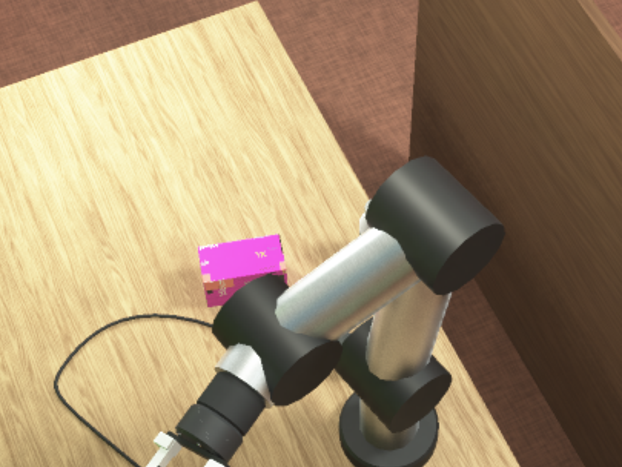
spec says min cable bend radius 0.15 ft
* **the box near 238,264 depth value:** 6.5 ft.
